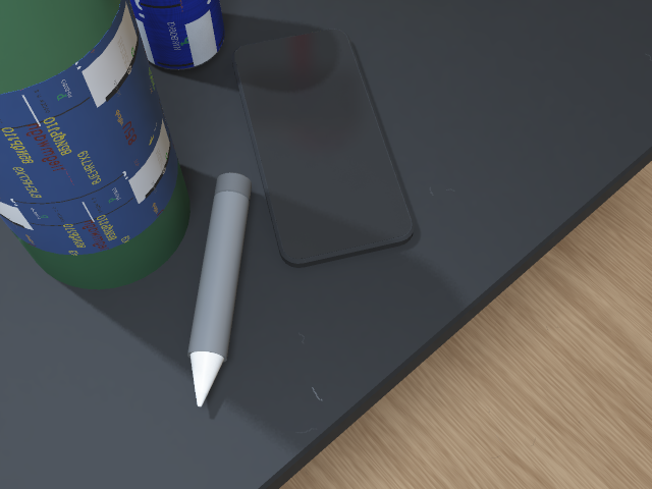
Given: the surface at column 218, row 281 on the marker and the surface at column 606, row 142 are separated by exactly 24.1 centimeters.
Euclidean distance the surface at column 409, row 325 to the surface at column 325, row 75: 16.2 centimeters
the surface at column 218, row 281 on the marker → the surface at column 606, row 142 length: 24.1 centimeters
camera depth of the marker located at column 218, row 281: 37 centimeters
